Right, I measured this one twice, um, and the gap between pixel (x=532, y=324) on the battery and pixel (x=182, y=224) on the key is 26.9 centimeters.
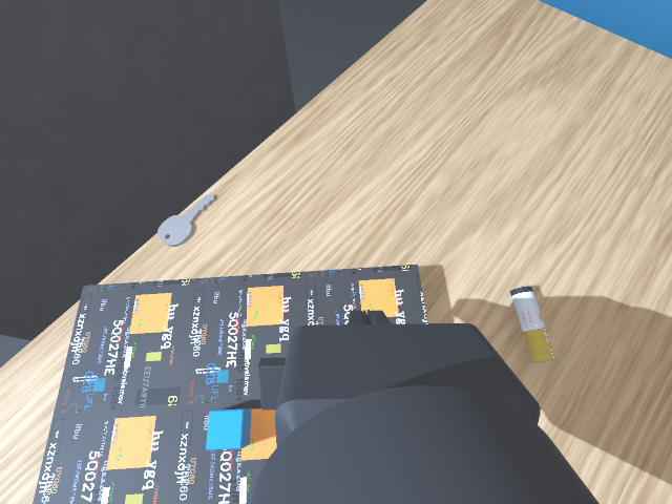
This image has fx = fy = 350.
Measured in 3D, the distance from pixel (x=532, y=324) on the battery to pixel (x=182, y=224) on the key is 26.9 centimeters.
